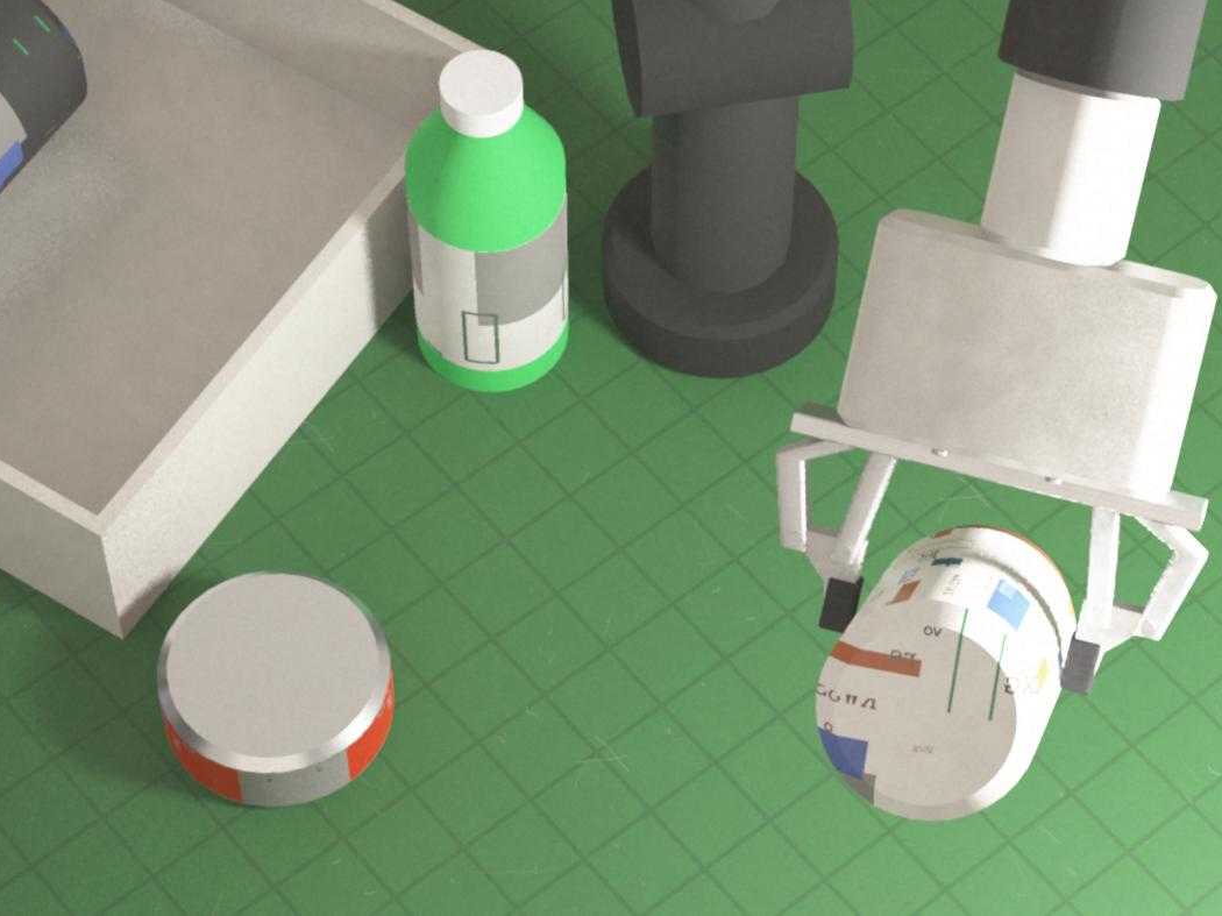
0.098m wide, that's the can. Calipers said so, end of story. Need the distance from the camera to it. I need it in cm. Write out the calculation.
True size = 9.8 cm (given)
Opposite edges: (162, 711), (390, 665)
Size in the image = sqrt((390 - 162)^2 + (711 - 665)^2) = 233 px
Focal length ≈ 3960 px
Distance = focal length * true size / size in the image = 3960 * 9.8 / 233 = 166.6 cm
